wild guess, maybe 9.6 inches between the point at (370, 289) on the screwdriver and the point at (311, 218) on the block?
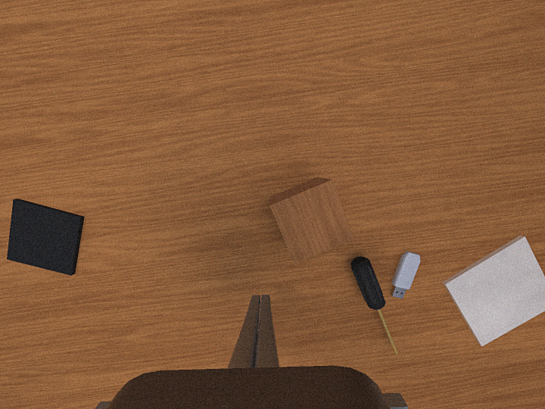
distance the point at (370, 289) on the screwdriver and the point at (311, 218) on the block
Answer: approximately 4.2 inches
